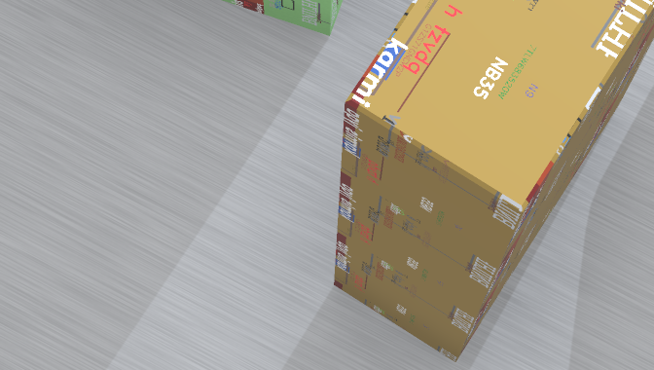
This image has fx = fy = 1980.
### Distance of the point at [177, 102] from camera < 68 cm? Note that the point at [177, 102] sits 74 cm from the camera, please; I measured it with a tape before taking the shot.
no

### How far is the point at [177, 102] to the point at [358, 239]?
about 14 cm

